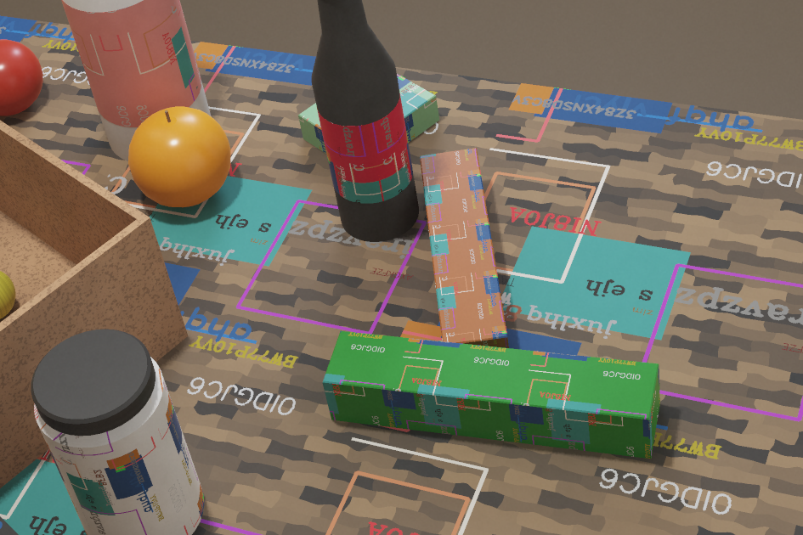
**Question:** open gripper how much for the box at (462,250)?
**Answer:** 0.043 m

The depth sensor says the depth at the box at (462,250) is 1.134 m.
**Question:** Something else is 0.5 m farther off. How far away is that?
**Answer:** 1.634 m

